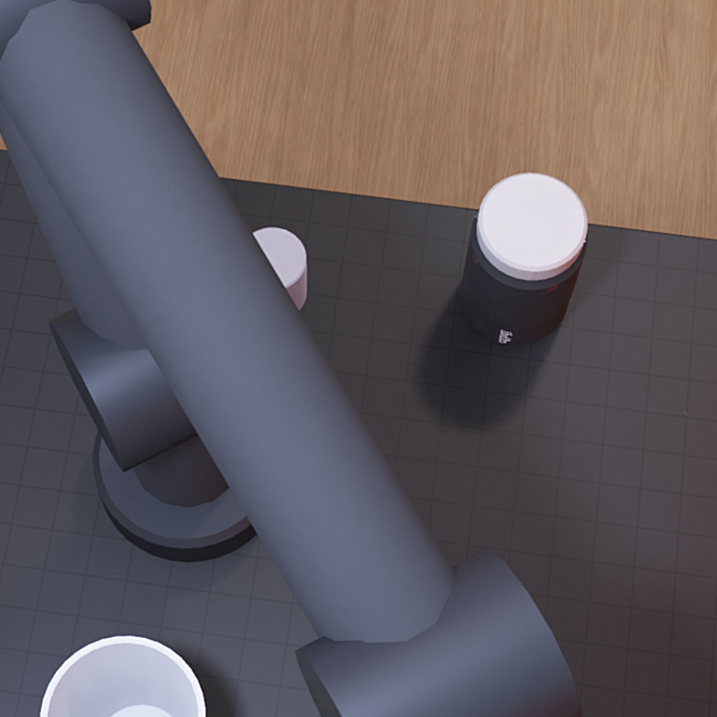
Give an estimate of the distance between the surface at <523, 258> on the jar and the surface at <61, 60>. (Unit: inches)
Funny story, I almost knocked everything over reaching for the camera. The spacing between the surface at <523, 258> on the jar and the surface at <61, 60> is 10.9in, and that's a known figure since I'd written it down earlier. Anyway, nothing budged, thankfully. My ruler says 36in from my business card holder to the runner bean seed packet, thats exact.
10.9in

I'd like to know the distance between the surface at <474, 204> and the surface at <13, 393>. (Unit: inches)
About 30in

